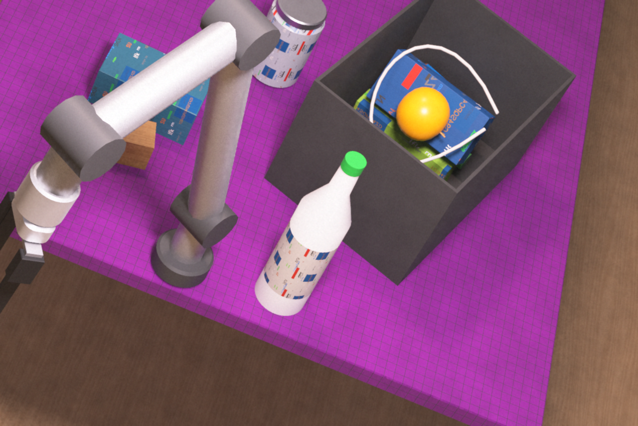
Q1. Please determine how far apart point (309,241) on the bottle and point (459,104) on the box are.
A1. About 0.39 m.

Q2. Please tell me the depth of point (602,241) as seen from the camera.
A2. About 4.14 m.

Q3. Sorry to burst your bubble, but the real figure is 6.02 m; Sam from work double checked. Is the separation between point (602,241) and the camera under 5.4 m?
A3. No.

